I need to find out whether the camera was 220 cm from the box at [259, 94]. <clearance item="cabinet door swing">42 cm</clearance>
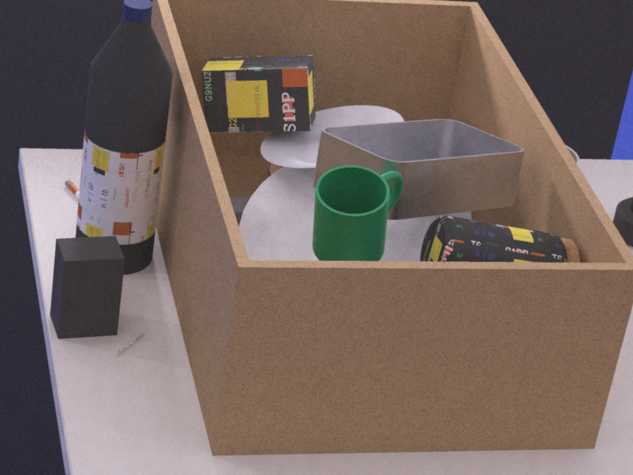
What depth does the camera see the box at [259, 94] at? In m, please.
2.24
